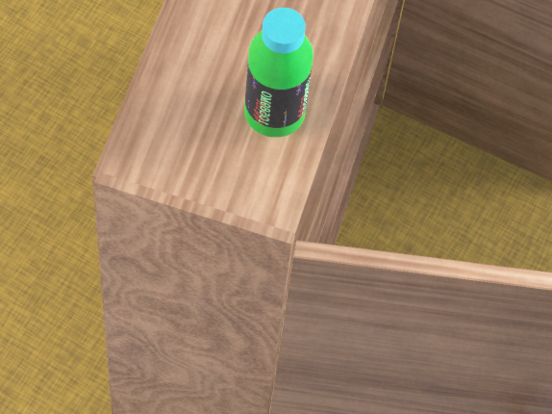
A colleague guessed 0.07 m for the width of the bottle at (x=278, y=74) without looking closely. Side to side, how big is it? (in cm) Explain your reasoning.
Depth ≈ 124.4 cm
Edges: (247, 68), (309, 76)
Apparent size = √((309 - 247)² + (76 - 68)²) = 63 px
Focal length ≈ 1730 px
Actual size = depth × apparent size / focal length = 124.4 × 63 / 1730 = 4.5 cm
